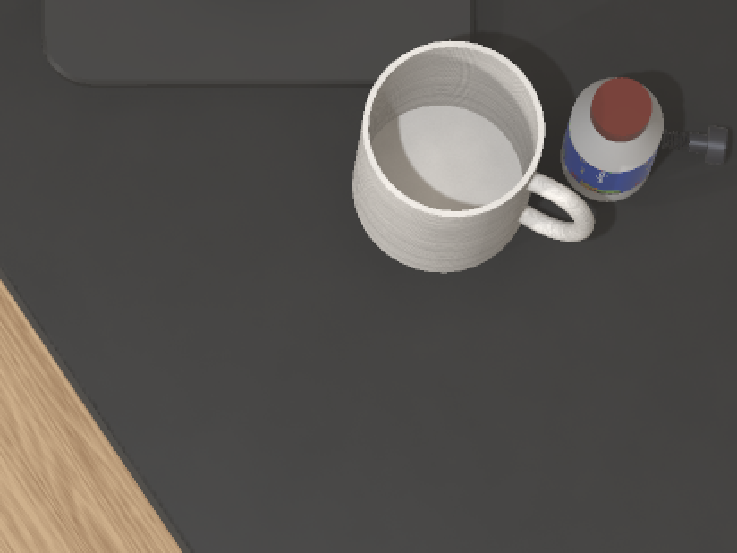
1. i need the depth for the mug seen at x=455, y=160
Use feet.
Around 11.6 feet
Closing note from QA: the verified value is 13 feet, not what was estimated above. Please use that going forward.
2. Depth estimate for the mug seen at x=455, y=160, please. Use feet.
13 feet
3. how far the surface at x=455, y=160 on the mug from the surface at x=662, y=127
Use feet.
Around 0.4 feet
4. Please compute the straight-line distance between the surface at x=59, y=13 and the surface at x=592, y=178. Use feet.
Around 1 foot
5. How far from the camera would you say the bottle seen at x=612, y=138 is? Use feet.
Around 12.7 feet
